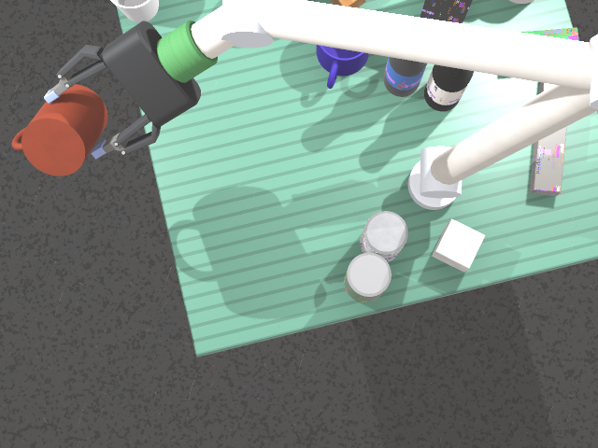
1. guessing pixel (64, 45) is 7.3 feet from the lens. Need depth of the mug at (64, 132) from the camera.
4.5 feet, roughly.
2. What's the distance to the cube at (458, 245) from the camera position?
5.5 feet.
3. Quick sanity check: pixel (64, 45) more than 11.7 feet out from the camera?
no
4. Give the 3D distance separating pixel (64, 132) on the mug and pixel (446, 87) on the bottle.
That's roughly 1.9 feet.
